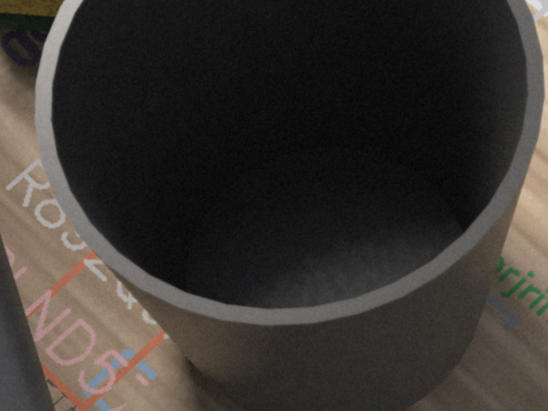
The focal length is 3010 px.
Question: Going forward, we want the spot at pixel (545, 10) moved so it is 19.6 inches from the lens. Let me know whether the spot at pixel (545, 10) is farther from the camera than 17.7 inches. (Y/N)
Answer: Y

